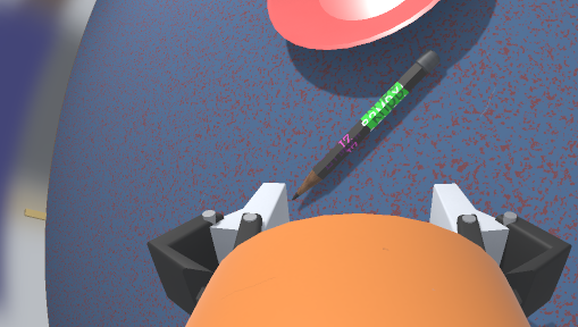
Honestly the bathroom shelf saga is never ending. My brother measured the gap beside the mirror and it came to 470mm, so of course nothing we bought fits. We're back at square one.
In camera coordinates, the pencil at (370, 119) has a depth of 171mm.
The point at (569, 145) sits 114mm from the camera.
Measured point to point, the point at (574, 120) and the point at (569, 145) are 13mm apart.
